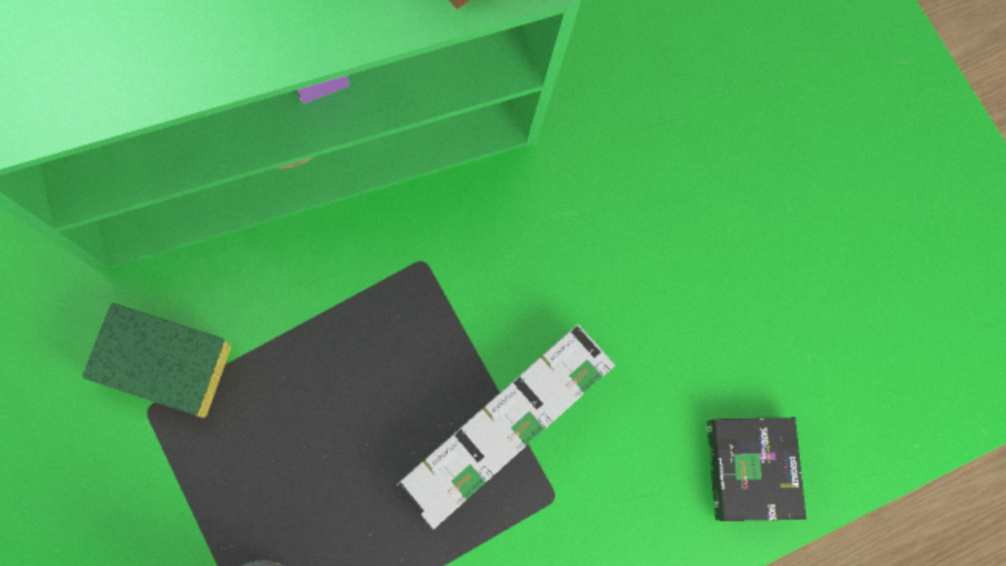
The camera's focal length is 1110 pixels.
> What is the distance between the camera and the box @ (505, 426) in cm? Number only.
90.8
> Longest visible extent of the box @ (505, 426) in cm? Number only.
19.7
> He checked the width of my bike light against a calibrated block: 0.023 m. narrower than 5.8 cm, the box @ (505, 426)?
Yes.
